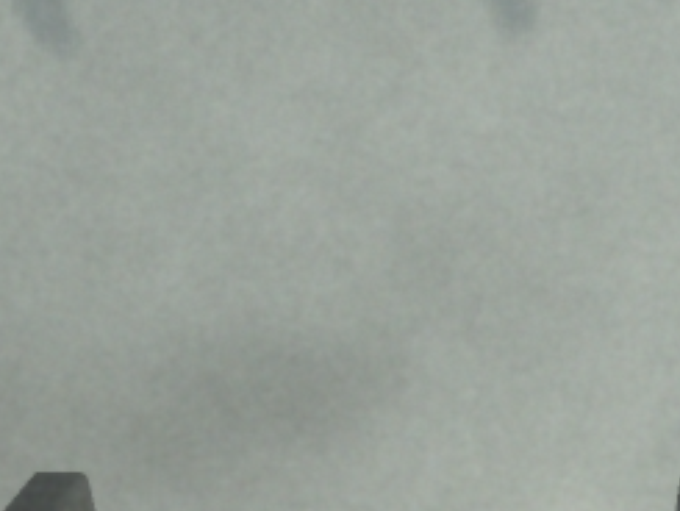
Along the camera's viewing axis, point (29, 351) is 0.2 meters out.
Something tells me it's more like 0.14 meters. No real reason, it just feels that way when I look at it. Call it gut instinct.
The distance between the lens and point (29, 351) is 0.2 meters.
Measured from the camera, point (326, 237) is 0.179 meters away.
